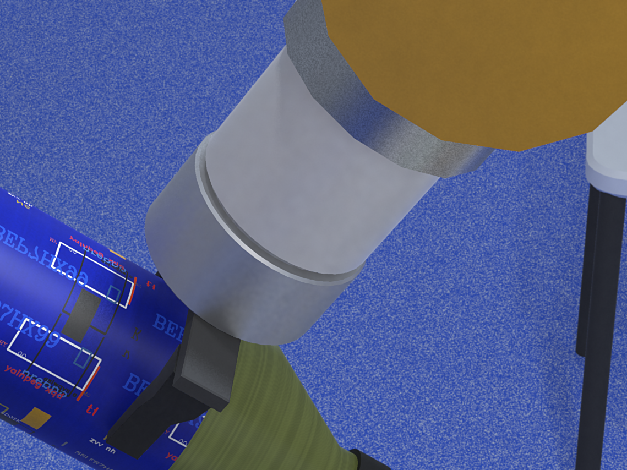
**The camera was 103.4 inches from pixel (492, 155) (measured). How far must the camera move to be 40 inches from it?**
63.4 inches

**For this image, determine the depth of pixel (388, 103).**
19.1 inches

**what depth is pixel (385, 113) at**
19.7 inches

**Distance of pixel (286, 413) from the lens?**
23 inches

